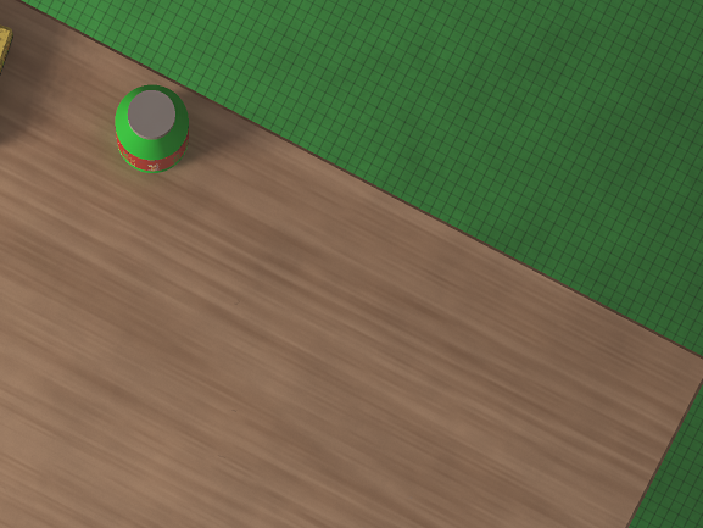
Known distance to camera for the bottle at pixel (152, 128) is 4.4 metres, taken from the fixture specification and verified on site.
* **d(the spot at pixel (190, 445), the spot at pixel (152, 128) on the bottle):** 0.31 metres
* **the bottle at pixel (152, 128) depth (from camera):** 4.4 metres
